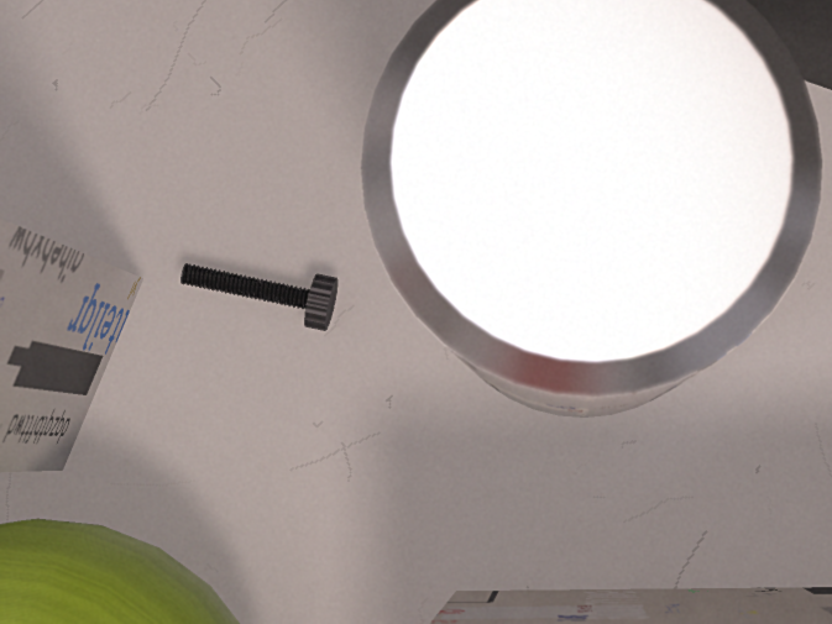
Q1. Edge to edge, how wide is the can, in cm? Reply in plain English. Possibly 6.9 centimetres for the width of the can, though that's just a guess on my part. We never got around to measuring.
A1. Width-wise, the can comes in at 5.2 centimetres.

